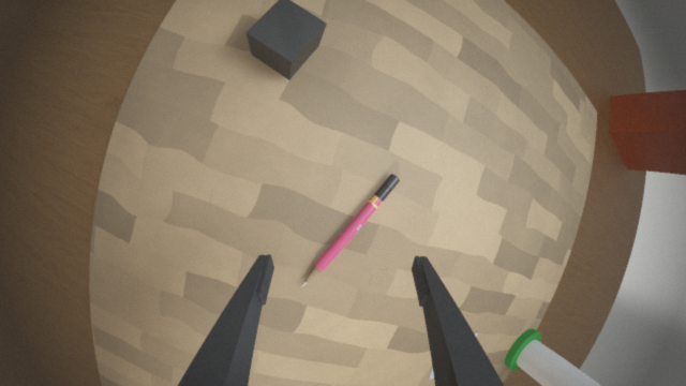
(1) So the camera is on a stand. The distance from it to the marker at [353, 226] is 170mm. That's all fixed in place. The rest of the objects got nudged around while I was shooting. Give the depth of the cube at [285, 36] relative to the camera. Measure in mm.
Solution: 123
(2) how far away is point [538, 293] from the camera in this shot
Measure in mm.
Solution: 247
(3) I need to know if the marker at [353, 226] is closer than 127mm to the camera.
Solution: Nope.
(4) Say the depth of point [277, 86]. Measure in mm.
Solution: 156
